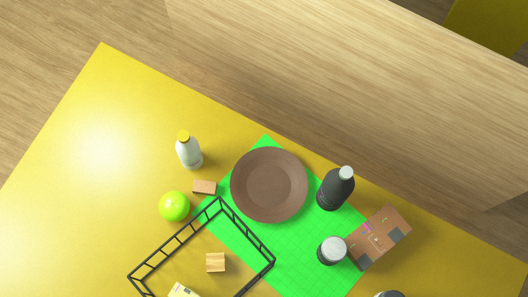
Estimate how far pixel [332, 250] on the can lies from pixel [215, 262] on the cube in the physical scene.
Approx. 1 foot.
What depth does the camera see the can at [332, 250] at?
Approx. 4.9 feet.
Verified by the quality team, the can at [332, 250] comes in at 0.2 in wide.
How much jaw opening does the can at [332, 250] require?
About 0.2 feet, going by the photo. Is 0.2 in a typo?
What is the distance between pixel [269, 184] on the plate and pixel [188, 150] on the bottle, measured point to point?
Approx. 0.9 feet.
